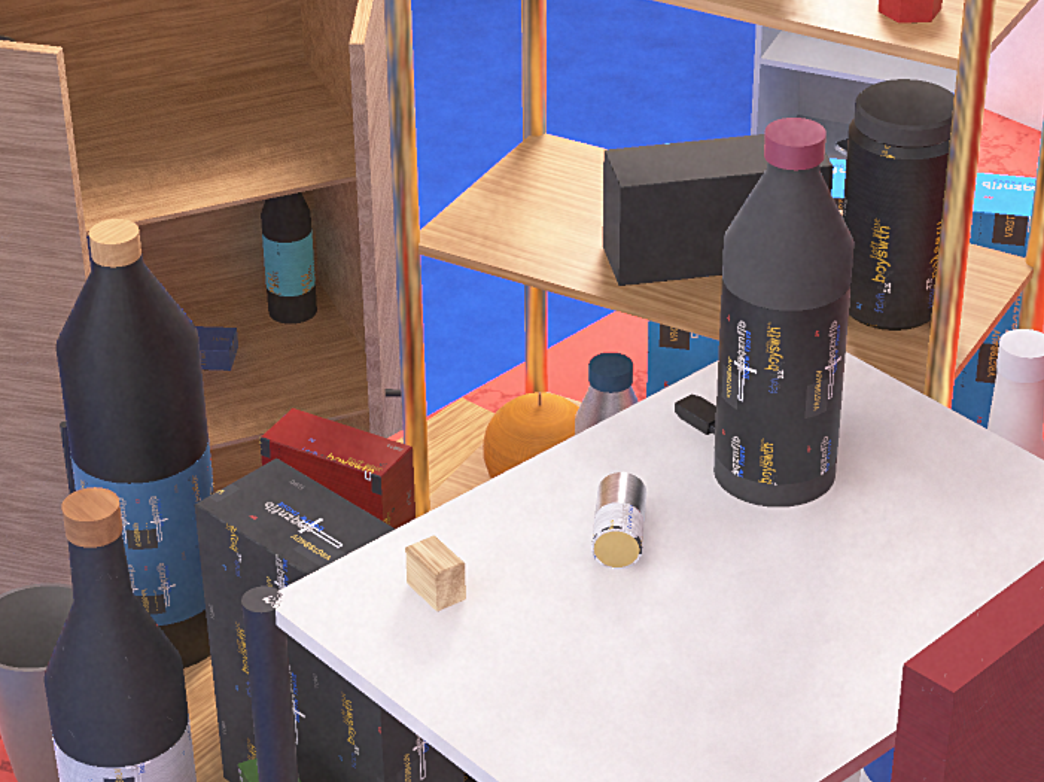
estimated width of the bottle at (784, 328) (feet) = 0.2
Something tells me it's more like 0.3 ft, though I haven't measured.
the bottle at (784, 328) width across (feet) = 0.2
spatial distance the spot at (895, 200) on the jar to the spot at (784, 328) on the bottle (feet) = 0.9
